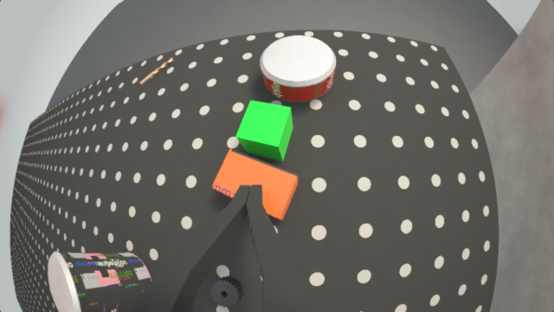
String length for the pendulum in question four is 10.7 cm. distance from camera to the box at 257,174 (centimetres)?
16.6

